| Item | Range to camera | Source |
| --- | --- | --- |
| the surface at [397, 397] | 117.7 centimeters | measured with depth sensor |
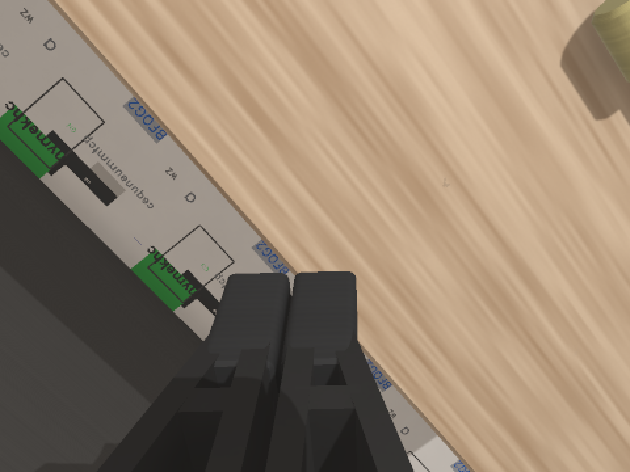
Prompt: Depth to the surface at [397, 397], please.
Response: 117.7 centimeters

